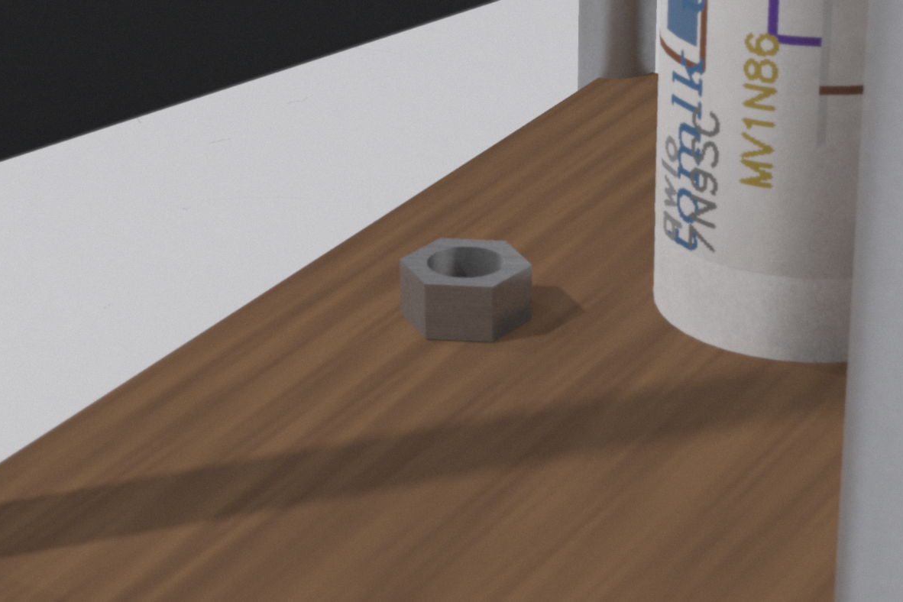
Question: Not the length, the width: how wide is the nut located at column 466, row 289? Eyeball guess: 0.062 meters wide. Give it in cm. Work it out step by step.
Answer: Distance from the camera: about 46.5 cm
Edges: (401, 289), (531, 291)
Size in the image = sqrt((531 - 401)^2 + (291 - 289)^2) = 130 px
Focal length: about 2790 px
Physical size = distance from the camera * size in the image / focal length = 46.5 * 130 / 2790 = 2.2 cm
